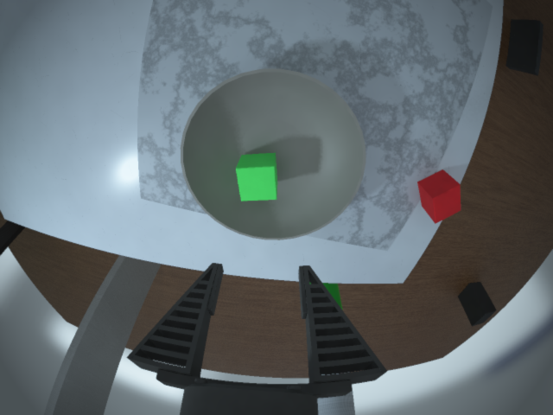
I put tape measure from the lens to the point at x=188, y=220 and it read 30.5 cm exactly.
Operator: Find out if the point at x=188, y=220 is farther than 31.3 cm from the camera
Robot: No
